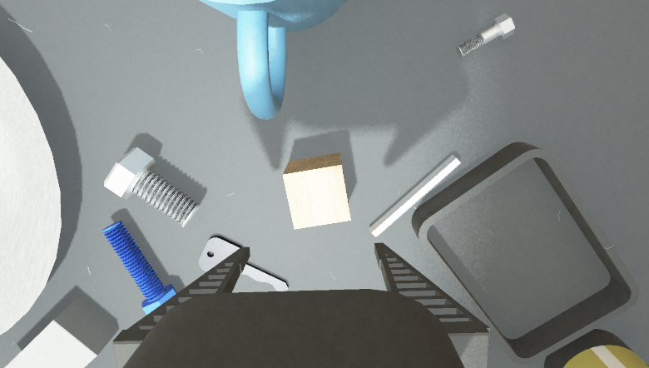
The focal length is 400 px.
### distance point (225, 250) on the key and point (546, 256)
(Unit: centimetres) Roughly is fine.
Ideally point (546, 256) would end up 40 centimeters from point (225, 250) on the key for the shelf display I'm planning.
approx. 18 centimeters

